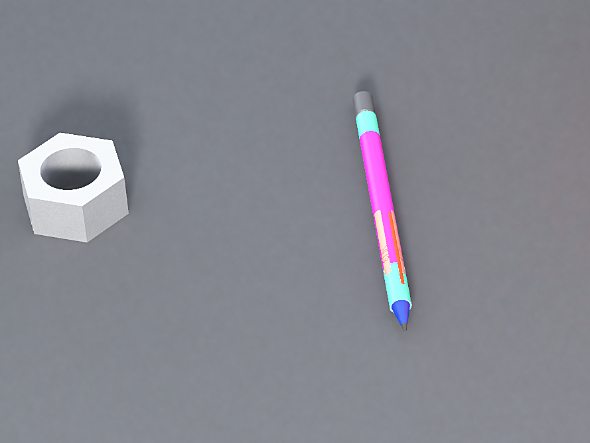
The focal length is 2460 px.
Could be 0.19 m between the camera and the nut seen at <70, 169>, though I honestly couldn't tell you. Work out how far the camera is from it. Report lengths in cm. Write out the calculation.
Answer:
True size ~ 3.3 cm
Edges: (24, 195), (124, 179)
Size in the image = sqrt((124 - 24)**2 + (195 - 179)**2) = 101 px
Distance = focal length * true size / size in the image = 2460 * 3.3 / 101 = 80.4 cm
